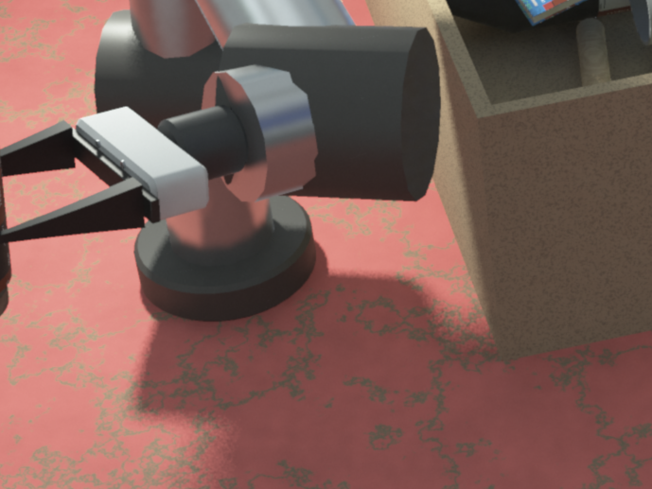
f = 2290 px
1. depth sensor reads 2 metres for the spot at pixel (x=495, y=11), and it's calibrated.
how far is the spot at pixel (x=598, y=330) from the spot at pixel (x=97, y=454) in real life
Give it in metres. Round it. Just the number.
0.4
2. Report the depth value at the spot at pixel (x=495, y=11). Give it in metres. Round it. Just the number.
2
